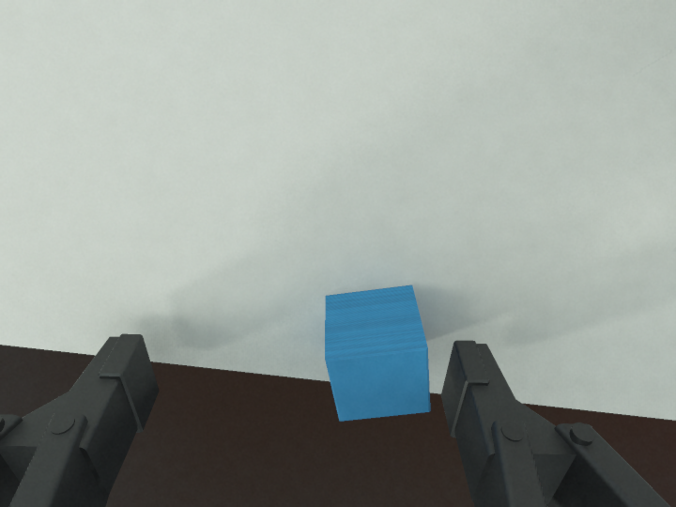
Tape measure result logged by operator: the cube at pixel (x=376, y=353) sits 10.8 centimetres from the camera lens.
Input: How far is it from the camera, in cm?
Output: 10.8 centimetres
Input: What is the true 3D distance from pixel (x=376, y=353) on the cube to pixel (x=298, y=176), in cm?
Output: around 4.7 centimetres
